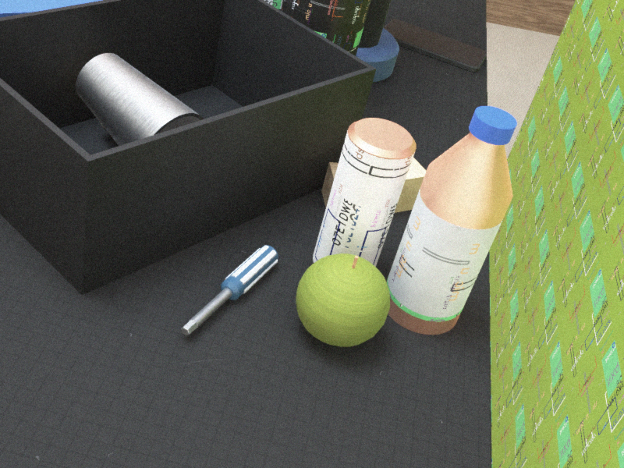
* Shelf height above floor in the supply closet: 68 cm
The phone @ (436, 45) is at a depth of 107.1 cm.
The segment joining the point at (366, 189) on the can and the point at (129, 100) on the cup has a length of 19.8 cm.
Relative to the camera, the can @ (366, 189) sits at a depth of 60 cm.
